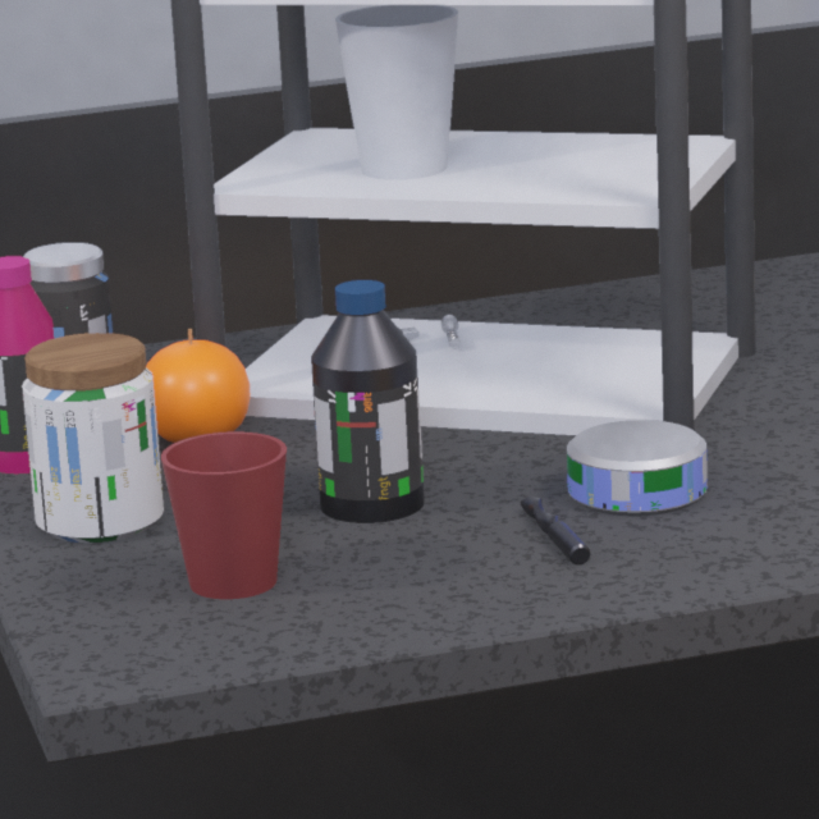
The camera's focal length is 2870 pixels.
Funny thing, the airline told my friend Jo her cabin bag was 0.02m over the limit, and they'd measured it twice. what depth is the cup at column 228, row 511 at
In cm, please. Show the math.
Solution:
Physical span ≈ 10.0 cm
Endpoints: (223, 433), (223, 598)
Apparent span = 598 - 433 = 165 px
Depth = focal length * physical span / apparent span = 2870 * 10.0 / 165 = 173.9 cm
